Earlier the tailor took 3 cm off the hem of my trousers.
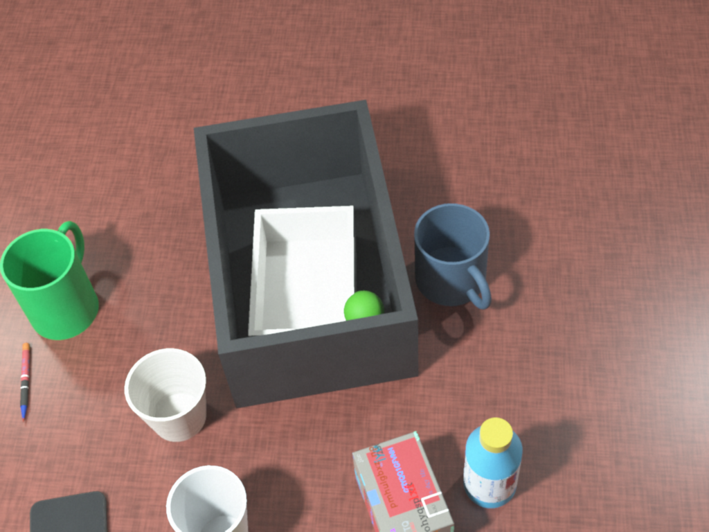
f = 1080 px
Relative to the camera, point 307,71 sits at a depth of 143 cm.
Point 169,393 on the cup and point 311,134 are 34 cm apart.
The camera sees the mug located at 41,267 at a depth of 123 cm.
